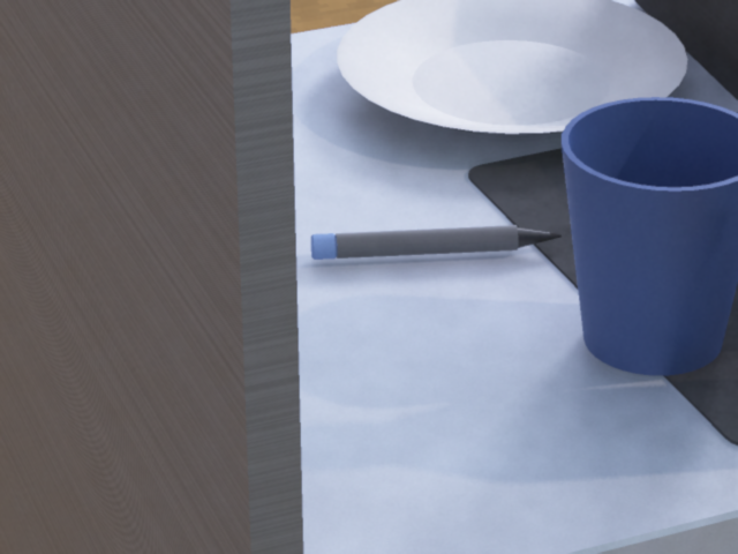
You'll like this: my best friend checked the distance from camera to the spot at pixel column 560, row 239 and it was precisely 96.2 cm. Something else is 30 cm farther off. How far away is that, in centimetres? 126.2
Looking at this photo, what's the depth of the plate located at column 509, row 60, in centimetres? 110
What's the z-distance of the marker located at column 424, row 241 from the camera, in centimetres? 94.5
